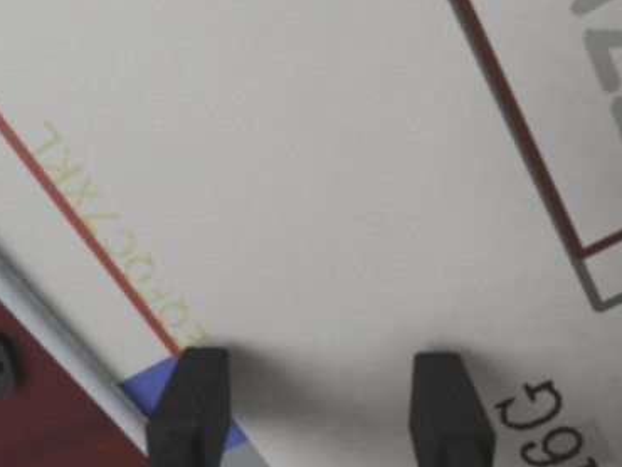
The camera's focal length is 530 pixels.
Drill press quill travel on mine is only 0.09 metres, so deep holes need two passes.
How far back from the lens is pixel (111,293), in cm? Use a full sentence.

Along the camera's viewing axis, pixel (111,293) is 12.4 centimetres out.

